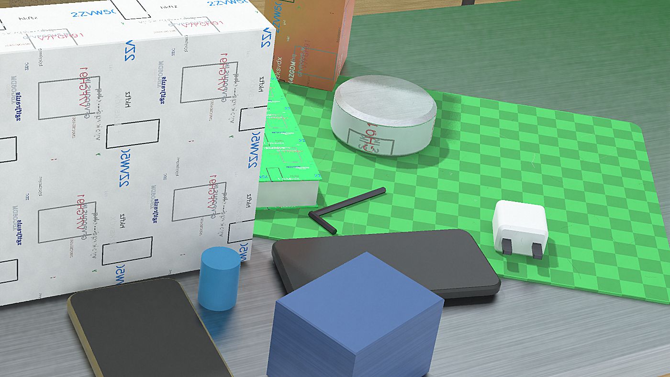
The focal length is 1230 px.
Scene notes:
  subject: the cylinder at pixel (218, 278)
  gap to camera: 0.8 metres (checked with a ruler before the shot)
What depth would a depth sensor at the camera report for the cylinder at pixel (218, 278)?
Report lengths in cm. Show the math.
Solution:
Distance from the camera = 80.0 cm (as stated)
There's nothing to calculate: the depth is 80.0 cm.
